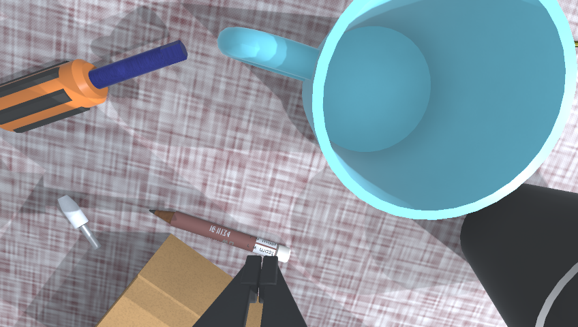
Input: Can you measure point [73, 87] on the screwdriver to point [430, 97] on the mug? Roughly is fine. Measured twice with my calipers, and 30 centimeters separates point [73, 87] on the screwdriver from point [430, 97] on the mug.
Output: 30 centimeters
